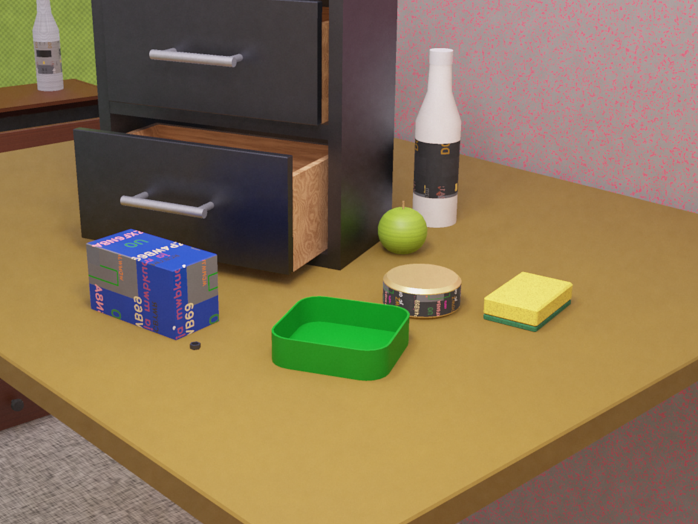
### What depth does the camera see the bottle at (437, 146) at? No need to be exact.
54 in.

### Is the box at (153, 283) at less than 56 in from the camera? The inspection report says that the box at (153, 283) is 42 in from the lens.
Yes.

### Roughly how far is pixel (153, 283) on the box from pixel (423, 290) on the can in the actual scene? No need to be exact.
11 in.

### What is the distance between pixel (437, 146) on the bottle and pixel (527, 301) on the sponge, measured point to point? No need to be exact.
13 in.

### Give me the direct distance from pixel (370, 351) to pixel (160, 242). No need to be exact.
11 in.

